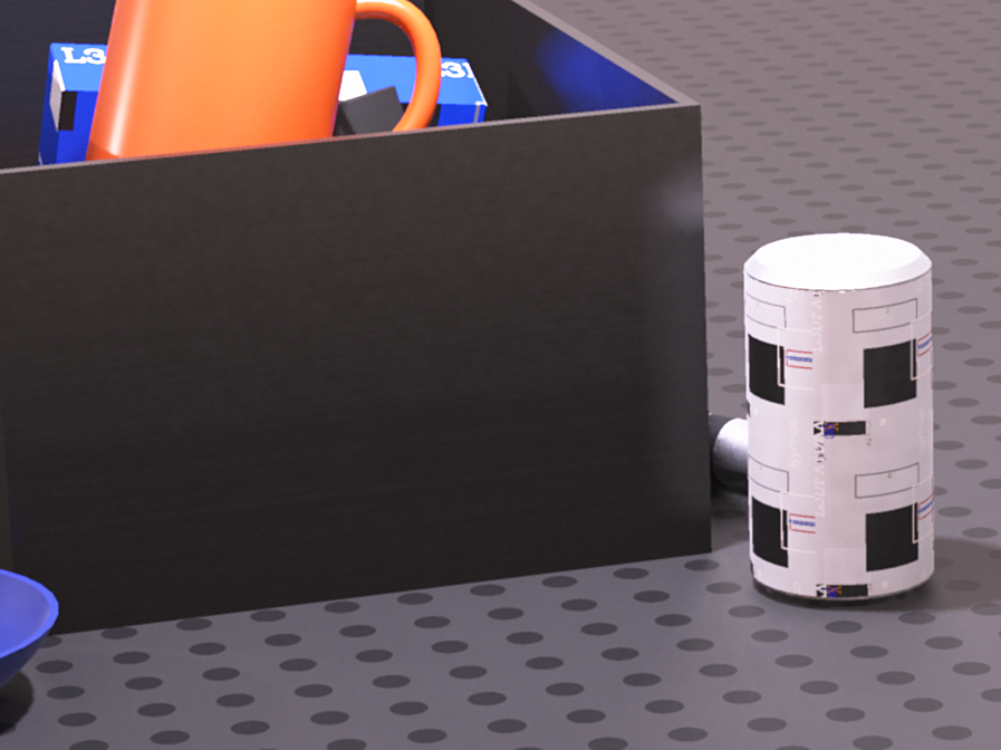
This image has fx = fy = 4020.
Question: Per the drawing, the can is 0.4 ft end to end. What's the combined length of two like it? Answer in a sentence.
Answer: Going by the figure you gave, it's 0.8 ft.

